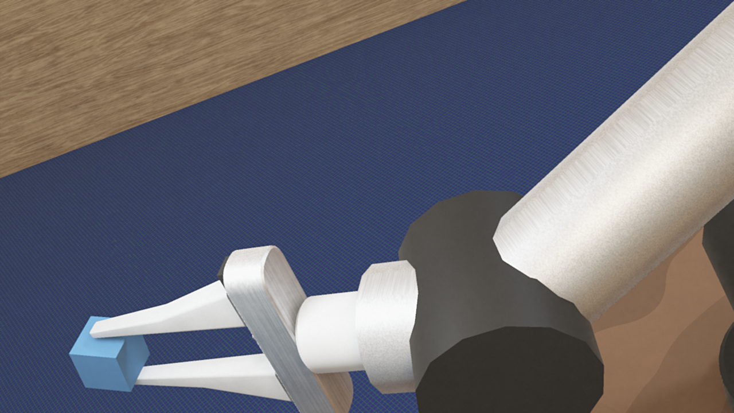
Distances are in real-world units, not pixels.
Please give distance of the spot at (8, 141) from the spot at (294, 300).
About 252.7 cm.
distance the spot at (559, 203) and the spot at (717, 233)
About 21.4 cm.
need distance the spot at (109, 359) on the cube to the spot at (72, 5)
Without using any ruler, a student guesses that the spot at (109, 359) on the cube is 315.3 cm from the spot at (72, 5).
About 219.4 cm.
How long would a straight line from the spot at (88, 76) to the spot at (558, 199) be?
About 246.1 cm.
